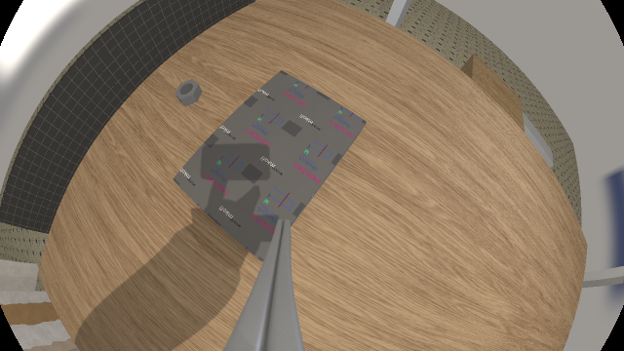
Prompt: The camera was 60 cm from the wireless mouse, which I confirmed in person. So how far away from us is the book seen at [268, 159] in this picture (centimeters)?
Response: 24

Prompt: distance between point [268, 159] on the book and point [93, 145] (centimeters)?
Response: 39

